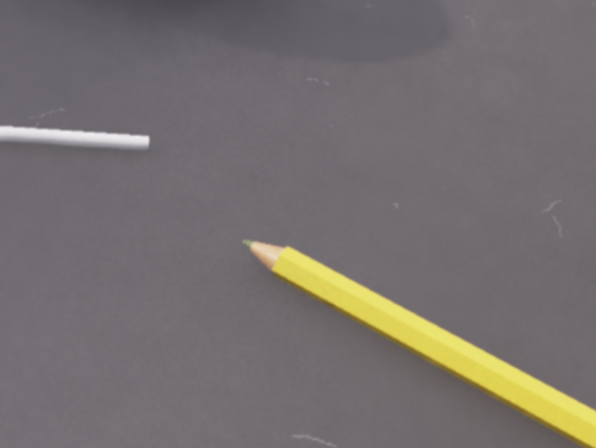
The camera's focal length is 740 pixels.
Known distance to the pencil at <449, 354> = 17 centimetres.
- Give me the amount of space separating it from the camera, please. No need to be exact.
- 17 centimetres from the camera.
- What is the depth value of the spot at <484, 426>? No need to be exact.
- Depth: 16 centimetres.
